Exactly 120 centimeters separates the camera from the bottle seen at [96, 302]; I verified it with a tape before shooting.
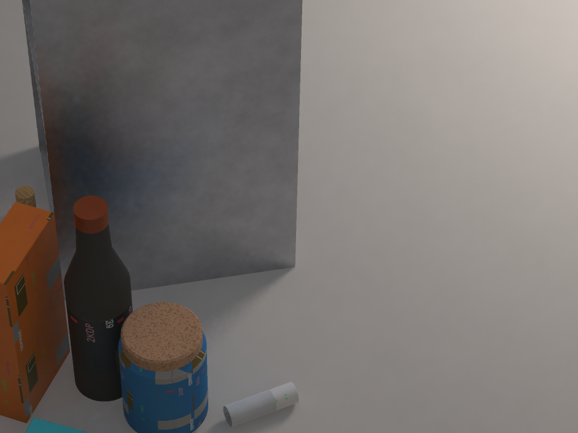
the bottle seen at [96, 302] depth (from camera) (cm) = 120
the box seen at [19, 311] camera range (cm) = 119
